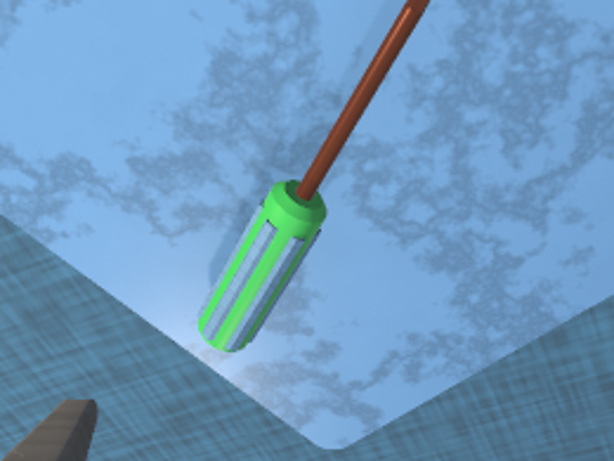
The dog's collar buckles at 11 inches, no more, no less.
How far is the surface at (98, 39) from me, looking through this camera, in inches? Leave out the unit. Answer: 9.2
